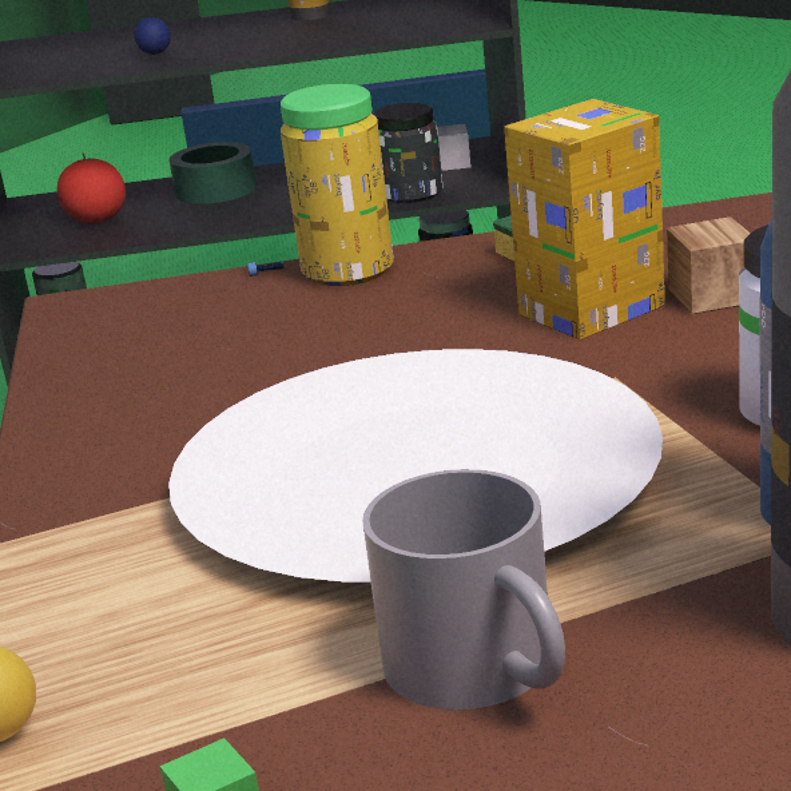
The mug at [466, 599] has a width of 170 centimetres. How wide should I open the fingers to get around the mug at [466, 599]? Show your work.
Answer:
170 centimetres can't be right, so I'll go by the picture.
Distance from the camera: about 69.0 cm
Endpoints: (374, 603), (546, 575)
Span in pixels = sqrt((546 - 374)^2 + (603 - 575)^2) = 174 px
Focal length: about 1630 px
True span = distance from the camera * span in pixels / focal length = 69.0 * 174 / 1630 = 7.4 cm
